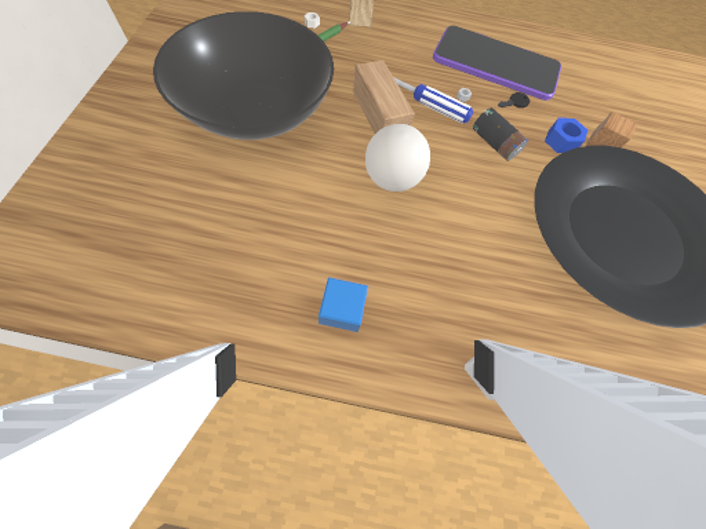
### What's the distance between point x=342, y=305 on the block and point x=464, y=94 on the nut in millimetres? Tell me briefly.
I'd say 293 mm.

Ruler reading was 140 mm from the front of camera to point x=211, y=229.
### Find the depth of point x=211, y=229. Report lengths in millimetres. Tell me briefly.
The camera is 140 mm from point x=211, y=229.

